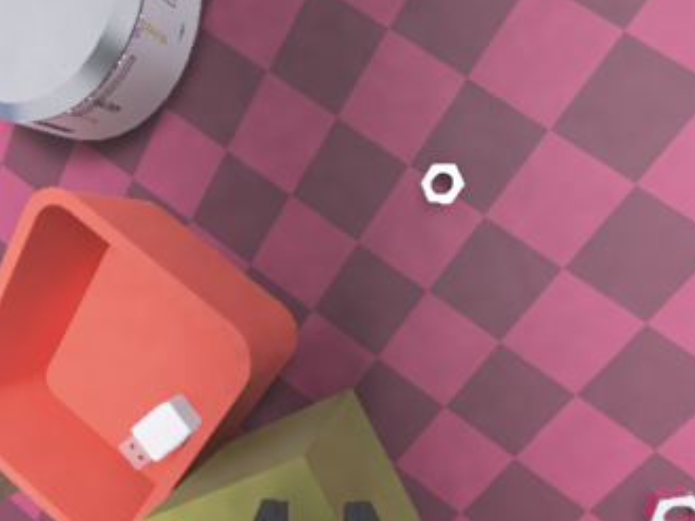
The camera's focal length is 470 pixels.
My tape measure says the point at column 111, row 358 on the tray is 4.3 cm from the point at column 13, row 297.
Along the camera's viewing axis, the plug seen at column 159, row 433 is 15.5 cm out.
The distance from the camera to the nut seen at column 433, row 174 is 14.5 cm.
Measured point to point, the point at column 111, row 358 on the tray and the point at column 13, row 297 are 4.3 cm apart.
